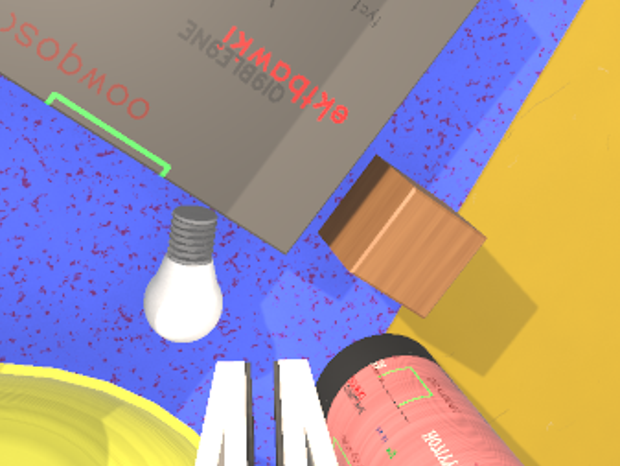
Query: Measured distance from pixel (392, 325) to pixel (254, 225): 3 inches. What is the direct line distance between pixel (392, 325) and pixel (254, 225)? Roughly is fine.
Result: 3 inches
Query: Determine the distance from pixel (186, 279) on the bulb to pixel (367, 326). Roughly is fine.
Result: 3 inches
